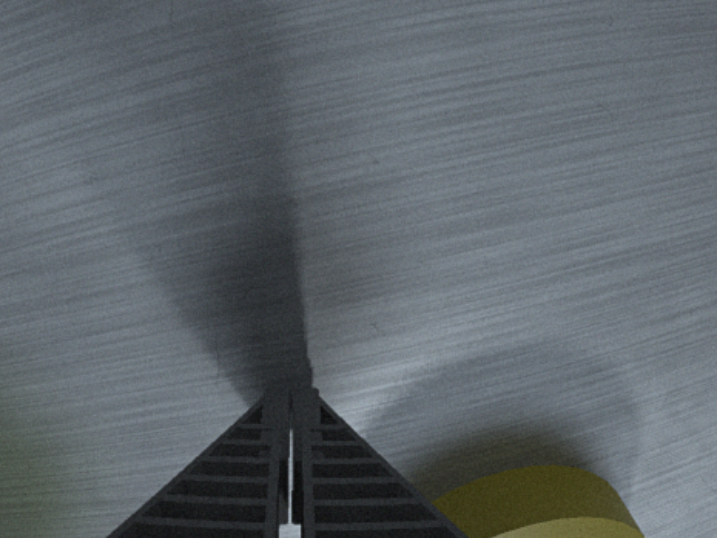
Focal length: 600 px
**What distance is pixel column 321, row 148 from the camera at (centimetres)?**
13.3 centimetres

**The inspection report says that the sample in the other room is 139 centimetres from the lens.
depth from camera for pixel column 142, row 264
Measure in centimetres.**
13.8 centimetres

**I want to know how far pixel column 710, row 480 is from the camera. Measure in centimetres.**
18.9 centimetres

